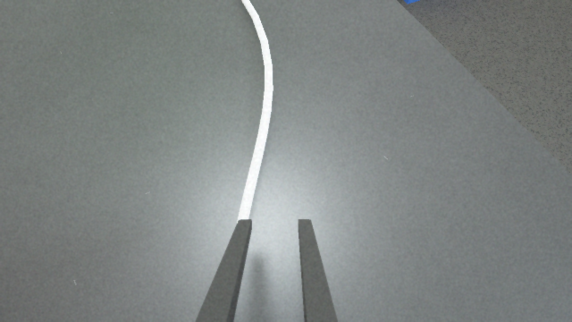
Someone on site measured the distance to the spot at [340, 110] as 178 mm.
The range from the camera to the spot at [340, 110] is 178 mm.
